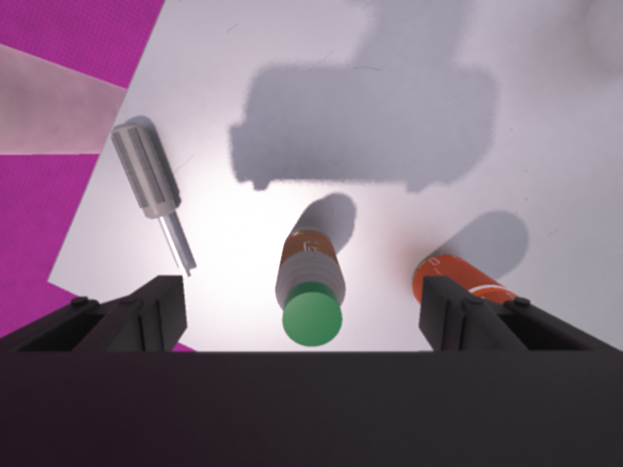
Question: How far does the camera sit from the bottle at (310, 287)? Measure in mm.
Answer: It's roughly 162 millimeters from the lens.

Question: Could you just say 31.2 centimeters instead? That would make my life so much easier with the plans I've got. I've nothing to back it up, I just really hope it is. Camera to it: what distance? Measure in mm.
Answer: Roughly 162 millimeters.

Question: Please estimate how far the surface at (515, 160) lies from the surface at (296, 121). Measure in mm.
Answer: About 177 millimeters apart.

